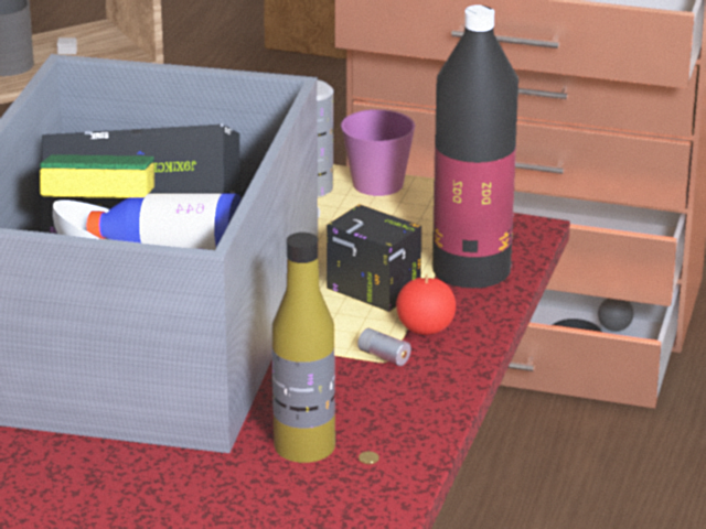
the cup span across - 0.07 metres
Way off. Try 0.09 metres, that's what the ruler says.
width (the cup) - 0.09 metres
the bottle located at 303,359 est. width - 0.07 metres
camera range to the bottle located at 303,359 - 2.58 metres
